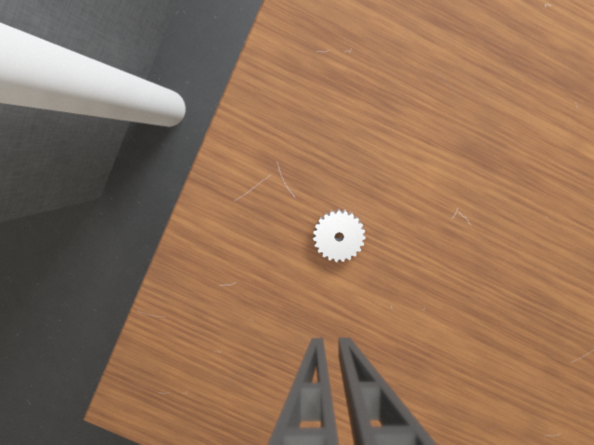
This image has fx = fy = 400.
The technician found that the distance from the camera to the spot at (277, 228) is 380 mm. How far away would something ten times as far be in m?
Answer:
It works out to 3.8 m.
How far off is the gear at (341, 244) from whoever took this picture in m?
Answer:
The depth is 0.366 m.
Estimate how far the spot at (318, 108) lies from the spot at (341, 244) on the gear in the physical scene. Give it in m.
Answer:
I get 0.124 m.
